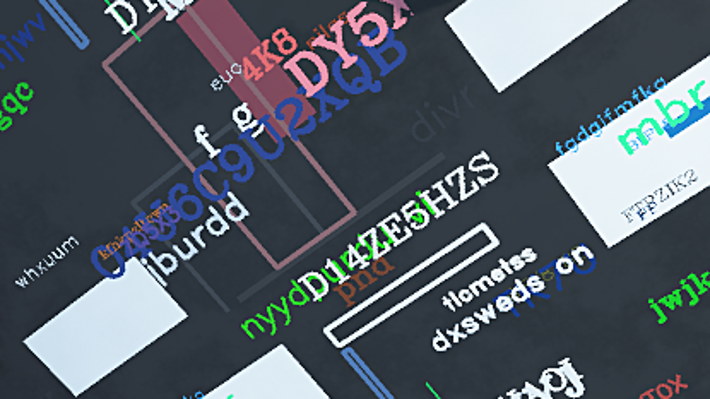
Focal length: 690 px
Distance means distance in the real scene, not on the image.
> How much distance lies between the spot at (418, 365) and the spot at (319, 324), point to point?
approximately 2.8 in
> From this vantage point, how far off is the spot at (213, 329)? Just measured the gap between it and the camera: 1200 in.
Roughly 18 in. The 1200 in figure must have the wrong number or unit.
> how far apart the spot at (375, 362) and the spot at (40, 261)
approximately 9.1 in
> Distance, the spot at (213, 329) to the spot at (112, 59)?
approximately 7.4 in
